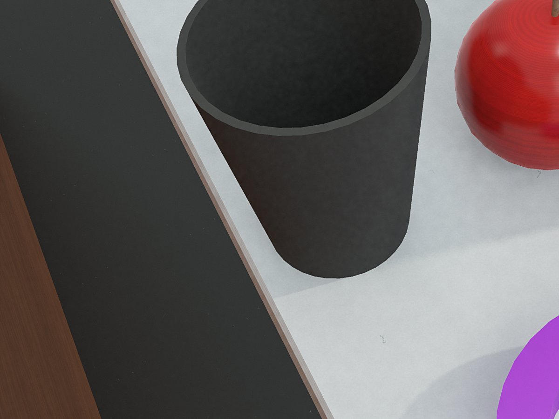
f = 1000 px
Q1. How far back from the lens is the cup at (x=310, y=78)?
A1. 14.9 in

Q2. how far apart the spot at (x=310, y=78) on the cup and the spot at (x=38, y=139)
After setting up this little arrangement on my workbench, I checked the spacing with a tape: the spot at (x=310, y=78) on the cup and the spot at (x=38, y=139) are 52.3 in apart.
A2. 52.3 in

